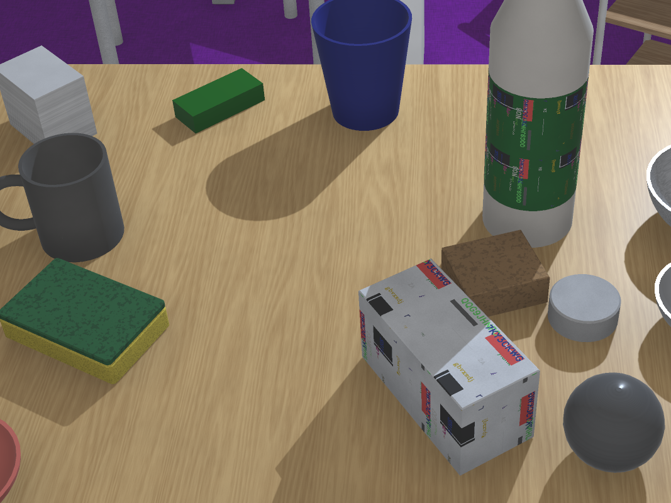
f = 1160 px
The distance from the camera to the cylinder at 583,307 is 87.3 cm.
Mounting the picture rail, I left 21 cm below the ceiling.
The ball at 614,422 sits 74.6 cm from the camera.
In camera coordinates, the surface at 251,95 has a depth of 112.2 cm.
